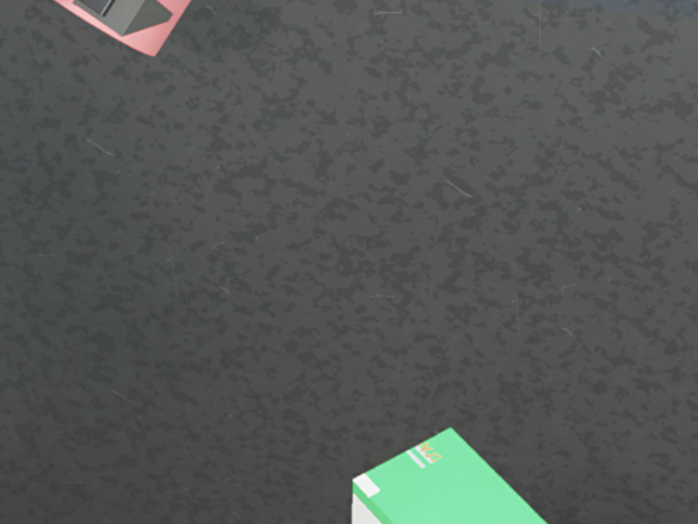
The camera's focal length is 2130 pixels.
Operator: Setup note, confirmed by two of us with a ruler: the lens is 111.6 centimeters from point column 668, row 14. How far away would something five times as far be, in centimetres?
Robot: 558 cm.
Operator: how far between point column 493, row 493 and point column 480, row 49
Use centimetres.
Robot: 29.8 cm.
